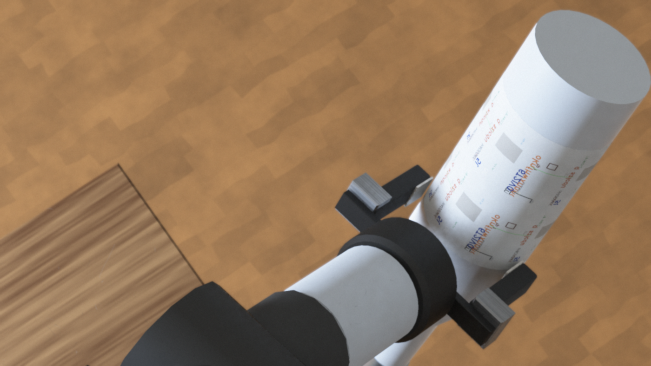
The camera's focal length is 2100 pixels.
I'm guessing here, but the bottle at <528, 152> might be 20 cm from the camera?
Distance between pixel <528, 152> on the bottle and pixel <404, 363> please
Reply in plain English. roughly 22.6 cm
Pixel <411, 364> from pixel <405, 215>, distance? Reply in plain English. Somewhere around 18.8 cm.
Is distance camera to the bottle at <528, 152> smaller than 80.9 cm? no
